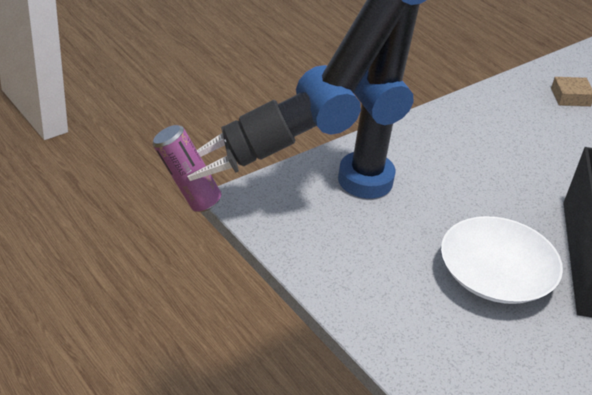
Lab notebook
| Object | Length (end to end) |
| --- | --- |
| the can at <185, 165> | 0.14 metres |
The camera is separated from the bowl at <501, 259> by 1.45 metres.
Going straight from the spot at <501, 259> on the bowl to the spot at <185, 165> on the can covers 0.51 metres.
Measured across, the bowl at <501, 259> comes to 0.18 metres.
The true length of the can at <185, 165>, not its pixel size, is 0.14 metres.
